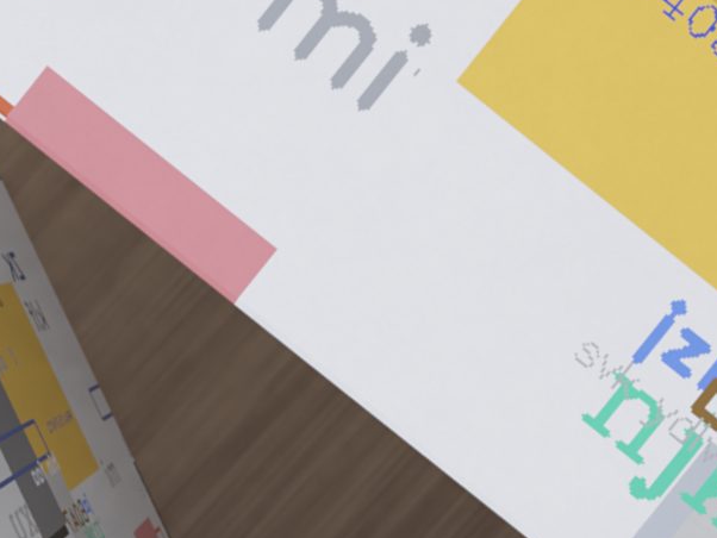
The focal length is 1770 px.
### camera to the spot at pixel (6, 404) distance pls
Depth: 0.295 meters.

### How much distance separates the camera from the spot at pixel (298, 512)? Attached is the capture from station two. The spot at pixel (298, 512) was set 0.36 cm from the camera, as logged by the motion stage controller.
0.36 cm can't be right. It looks like about 0.36 meters.

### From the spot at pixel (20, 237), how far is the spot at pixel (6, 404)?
They're about 0.066 meters apart.

